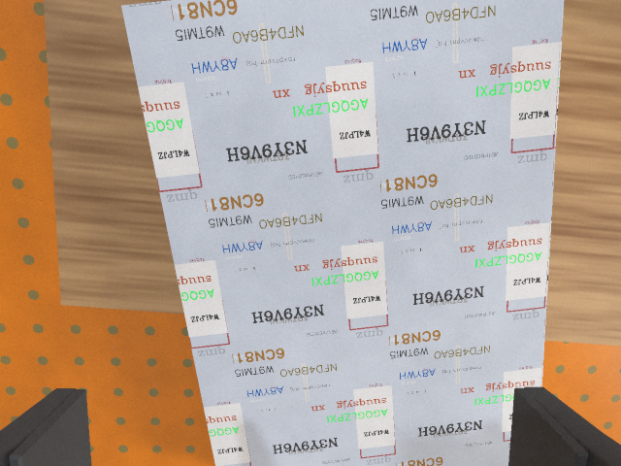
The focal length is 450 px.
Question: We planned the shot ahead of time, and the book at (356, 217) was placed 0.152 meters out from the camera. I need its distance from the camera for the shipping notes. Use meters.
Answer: 0.152

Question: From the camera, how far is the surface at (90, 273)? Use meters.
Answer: 0.176

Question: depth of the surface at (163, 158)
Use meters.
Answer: 0.143

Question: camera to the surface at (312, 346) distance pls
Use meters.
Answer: 0.165

